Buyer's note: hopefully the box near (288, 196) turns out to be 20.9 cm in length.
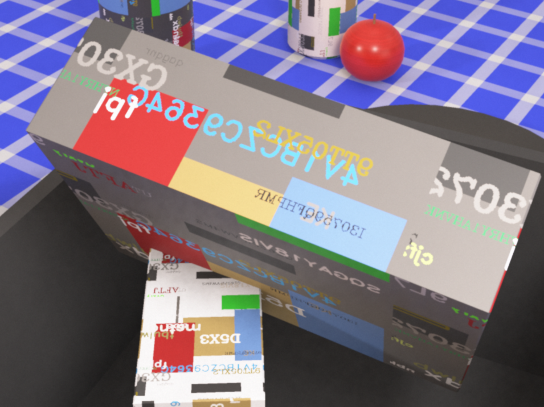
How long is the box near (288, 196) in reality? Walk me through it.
Depth ≈ 37.6 cm
Endpoints: (44, 99), (501, 284)
Apparent size = √((501 − 44)² + (284 − 99)²) = 493 px
Focal length ≈ 940 px
Real size = depth × apparent size / focal length = 37.6 × 493 / 940 = 19.7 cm
